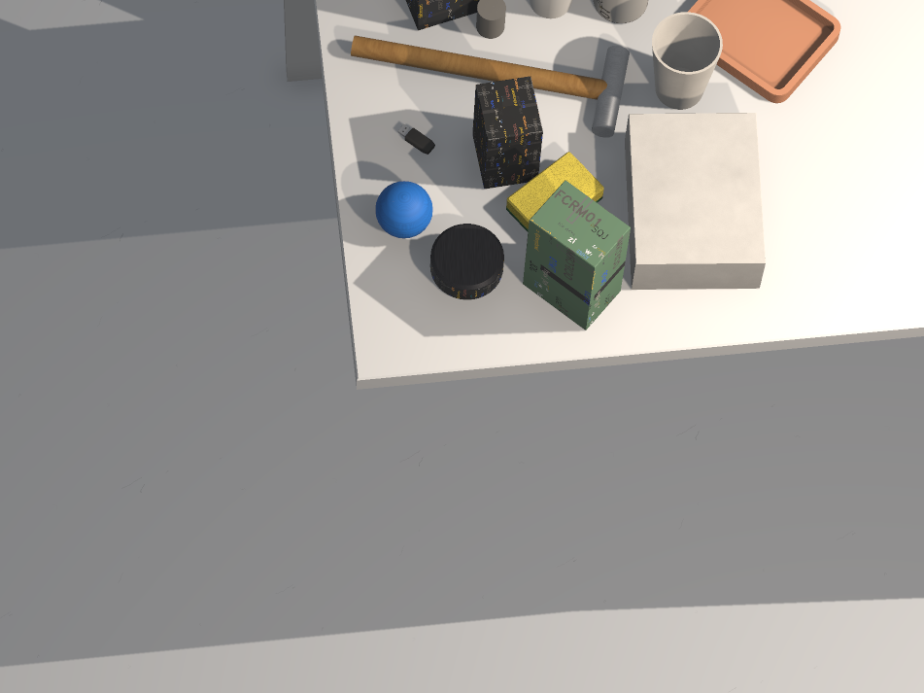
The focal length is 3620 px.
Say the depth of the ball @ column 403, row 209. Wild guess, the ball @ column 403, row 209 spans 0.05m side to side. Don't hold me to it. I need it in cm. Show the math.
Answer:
Actual span ≈ 6.5 cm
Edge pixels: (375, 209), (431, 209)
Span in pixels = 431 − 375 = 56 px
Distance from the camera = focal length × actual span / span in pixels = 3620 × 6.5 / 56 = 420.2 cm
